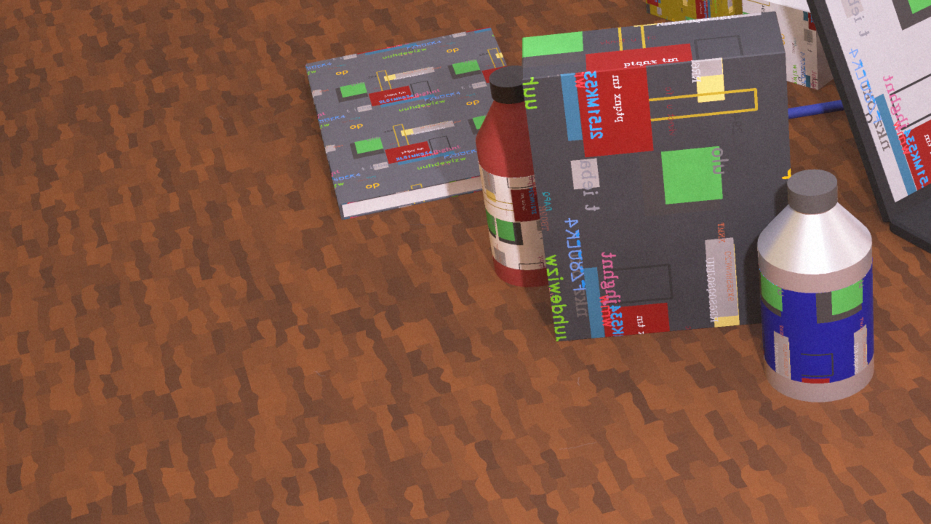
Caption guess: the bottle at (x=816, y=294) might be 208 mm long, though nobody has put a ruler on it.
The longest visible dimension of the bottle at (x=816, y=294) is 151 mm.
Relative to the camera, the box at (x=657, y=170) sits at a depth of 1242 mm.
